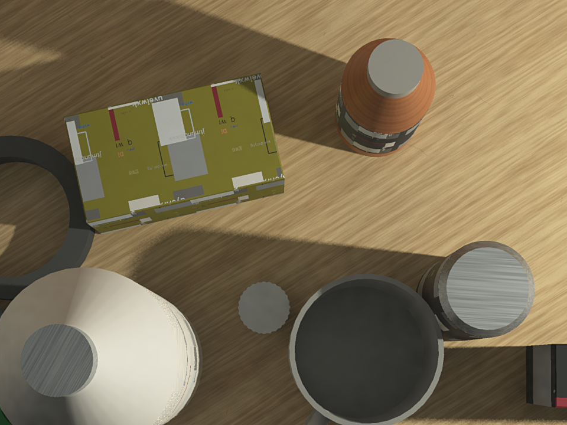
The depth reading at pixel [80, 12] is 90.9 cm.
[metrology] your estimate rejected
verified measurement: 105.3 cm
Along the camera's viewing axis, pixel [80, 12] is 105.3 cm out.
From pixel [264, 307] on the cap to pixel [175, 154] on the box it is 13.6 cm.
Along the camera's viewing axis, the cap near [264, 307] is 101 cm out.
